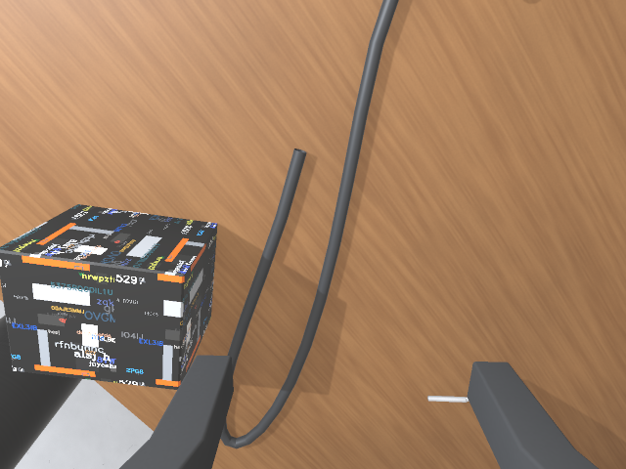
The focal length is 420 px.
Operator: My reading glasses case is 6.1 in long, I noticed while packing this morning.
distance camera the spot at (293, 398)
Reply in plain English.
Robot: Estimated at 10 in.
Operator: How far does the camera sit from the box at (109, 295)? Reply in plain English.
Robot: Roughly 6.3 in from the viewpoint.
